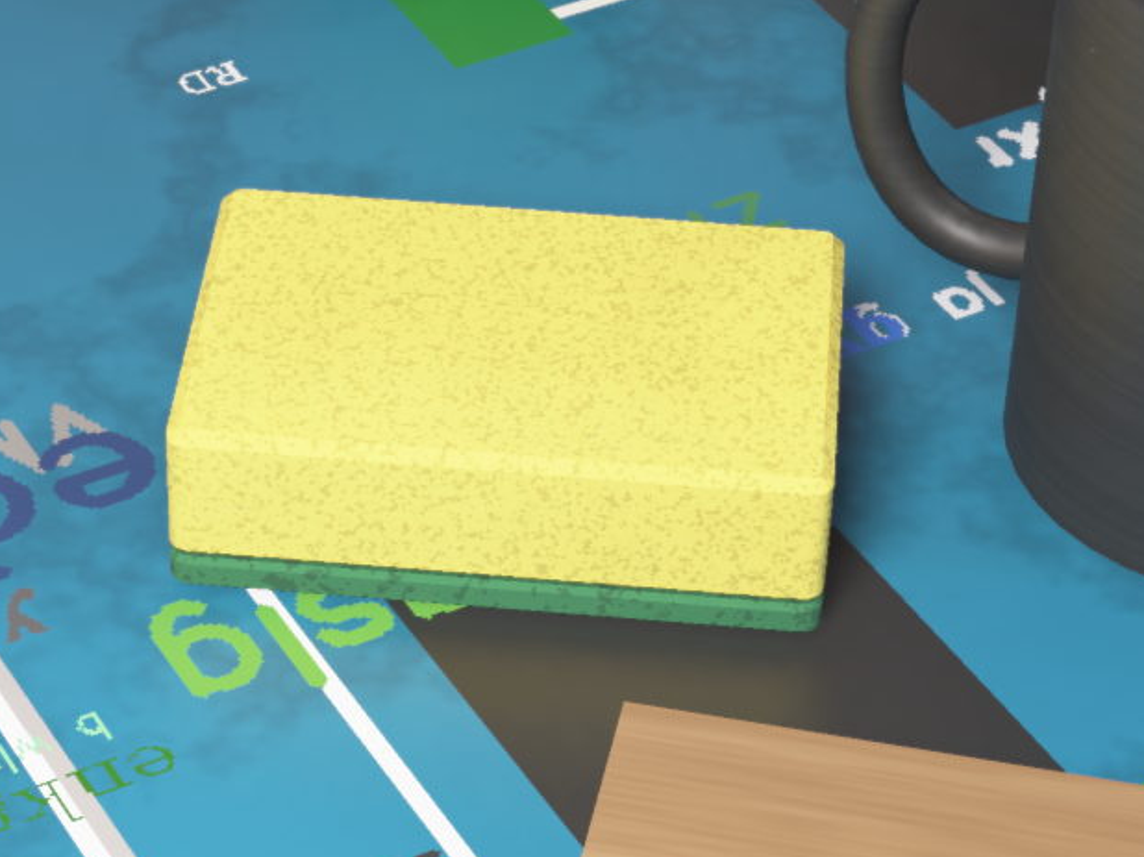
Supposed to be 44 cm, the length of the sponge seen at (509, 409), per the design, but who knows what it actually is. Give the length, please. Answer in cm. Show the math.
Distance from the camera ~ 66.2 cm
Edge pixels: (178, 384), (835, 433)
Size in pixels = sqrt((835 - 178)**2 + (433 - 384)**2) = 659 px
Focal length ~ 4180 px
Physical size = distance from the camera * size in pixels / focal length = 66.2 * 659 / 4180 = 10.4 cm
